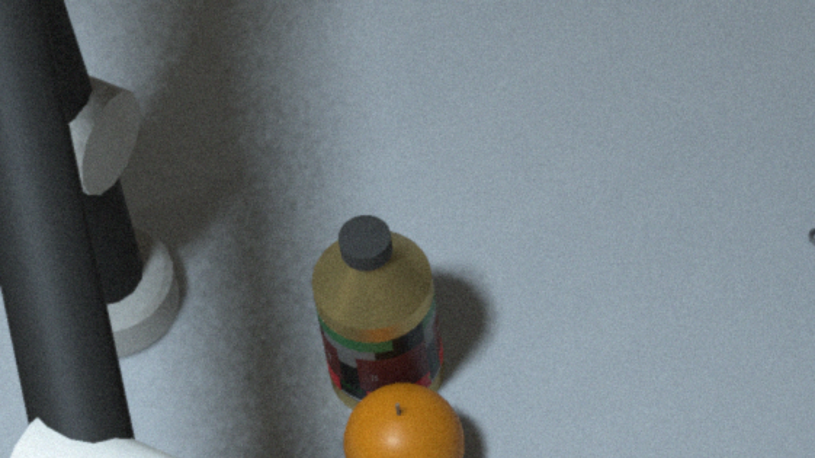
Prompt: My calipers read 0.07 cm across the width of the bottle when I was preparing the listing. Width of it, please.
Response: About 0.07 m, going by the photo. Is 0.07 cm a typo?

